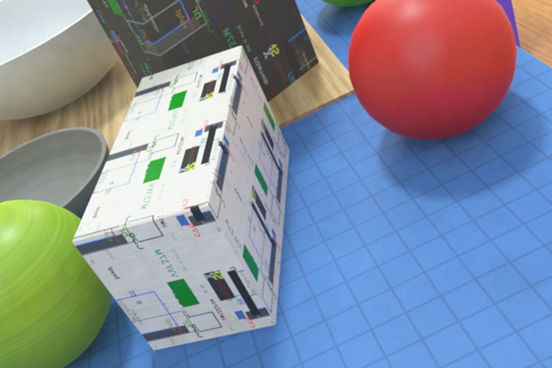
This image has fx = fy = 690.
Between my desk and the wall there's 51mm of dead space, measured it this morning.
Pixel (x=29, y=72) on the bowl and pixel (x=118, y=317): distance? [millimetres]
234 millimeters.

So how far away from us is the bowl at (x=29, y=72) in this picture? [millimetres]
492 millimeters.

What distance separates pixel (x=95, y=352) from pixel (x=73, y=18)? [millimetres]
408 millimeters.

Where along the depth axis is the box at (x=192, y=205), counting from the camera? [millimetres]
256 millimeters.

